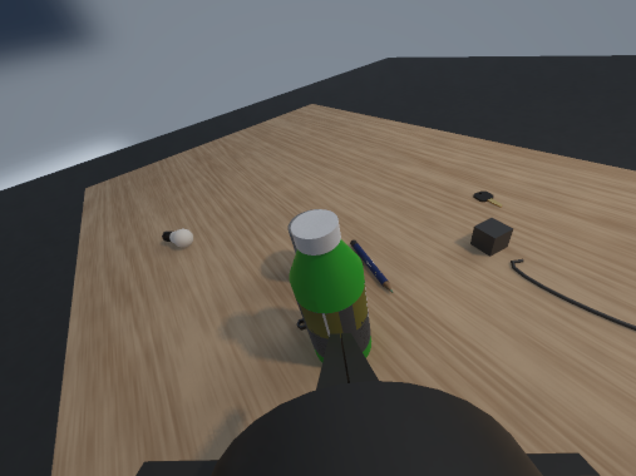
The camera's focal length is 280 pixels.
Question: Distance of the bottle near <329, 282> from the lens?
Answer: Roughly 17.6 cm.

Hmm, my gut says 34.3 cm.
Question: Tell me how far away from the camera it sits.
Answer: Roughly 17.6 cm.

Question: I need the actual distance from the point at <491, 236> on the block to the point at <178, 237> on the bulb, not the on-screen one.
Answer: Roughly 40 cm.

